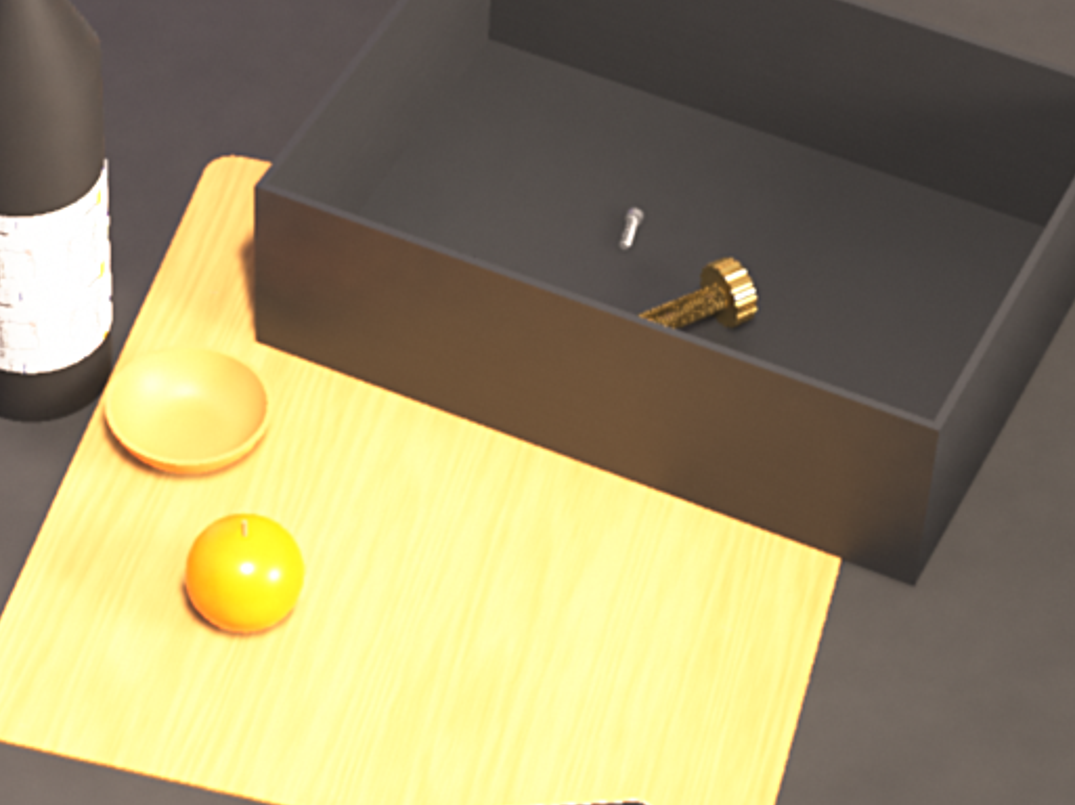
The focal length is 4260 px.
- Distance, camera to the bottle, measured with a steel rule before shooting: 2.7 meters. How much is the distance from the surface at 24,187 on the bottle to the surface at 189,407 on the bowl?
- Around 0.23 meters
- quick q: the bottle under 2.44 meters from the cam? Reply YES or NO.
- NO
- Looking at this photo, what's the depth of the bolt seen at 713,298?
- Around 2.89 meters
